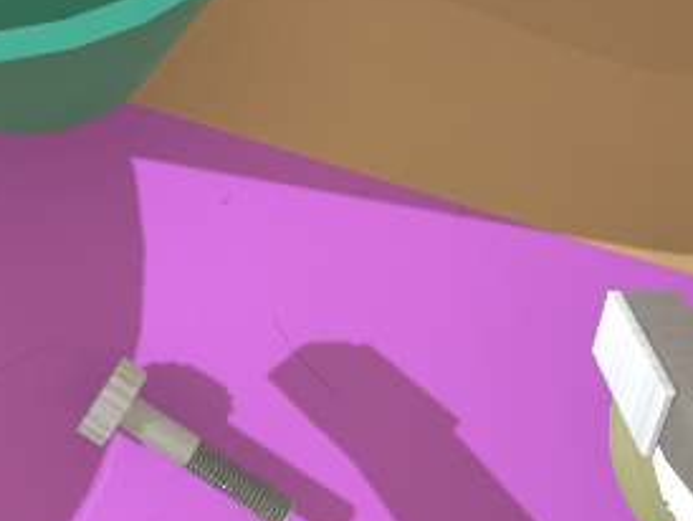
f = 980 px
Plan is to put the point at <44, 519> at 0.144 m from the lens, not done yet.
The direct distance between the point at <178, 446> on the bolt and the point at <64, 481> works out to 0.023 m.
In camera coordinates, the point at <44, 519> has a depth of 0.171 m.
